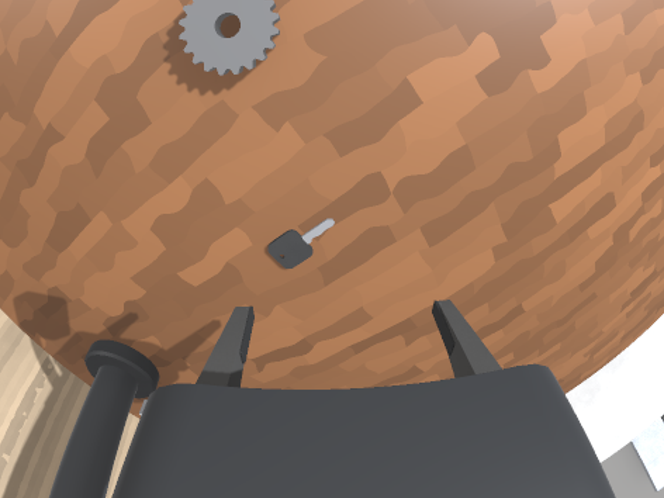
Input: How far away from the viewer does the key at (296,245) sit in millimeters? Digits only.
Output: 245
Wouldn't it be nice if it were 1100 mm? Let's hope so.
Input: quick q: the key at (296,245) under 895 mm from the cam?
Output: Yes
